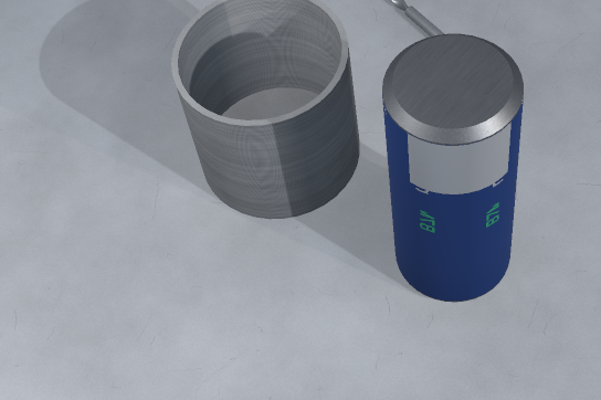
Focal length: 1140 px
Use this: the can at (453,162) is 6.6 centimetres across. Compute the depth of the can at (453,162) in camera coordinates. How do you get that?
True span = 6.6 cm, as given
Edges: (388, 167), (517, 167)
Span in the image = 517 − 388 = 129 px
Distance = focal length × true span ÷ span in the image = 1140 × 6.6 ÷ 129 = 58.3 cm
